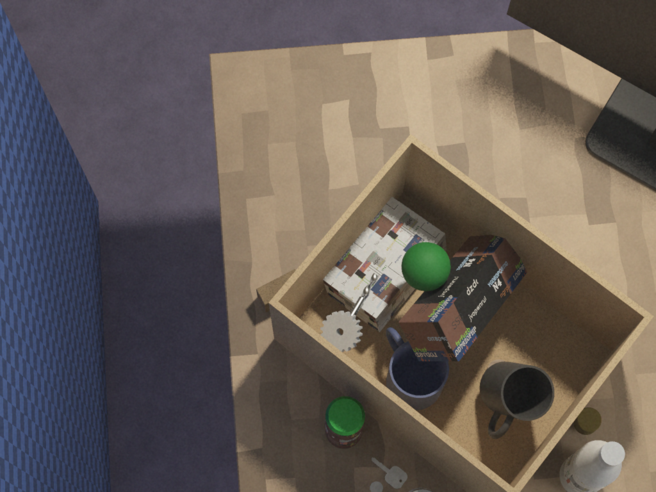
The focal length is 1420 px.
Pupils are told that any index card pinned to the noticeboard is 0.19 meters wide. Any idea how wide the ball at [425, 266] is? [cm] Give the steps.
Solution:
Depth ≈ 190.4 cm
Edges: (408, 249), (443, 283)
Size in the image = √((443 − 408)² + (283 − 249)²) = 49 px
True size = depth × size in the image ÷ focal length = 190.4 × 49 ÷ 1420 = 6.6 cm
